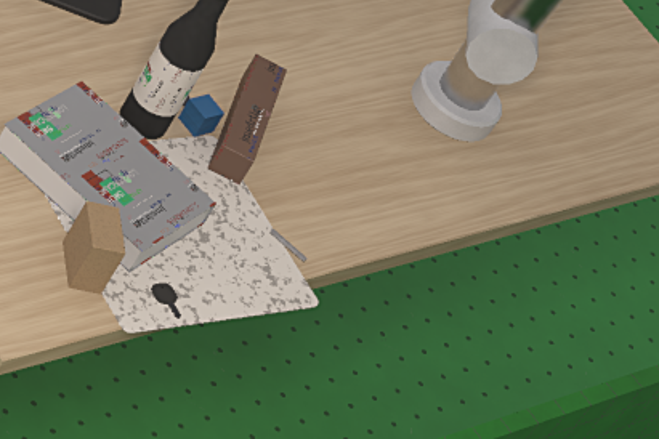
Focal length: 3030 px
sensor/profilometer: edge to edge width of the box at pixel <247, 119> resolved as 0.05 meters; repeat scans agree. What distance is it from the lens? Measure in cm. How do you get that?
Real span = 5.0 cm (your figure)
Opposite edges: (230, 112), (266, 126)
Span in the image = √((266 − 230)² + (126 − 112)²) = 39 px
Distance = focal length × real span ÷ span in the image = 3030 × 5.0 ÷ 39 = 388.5 cm
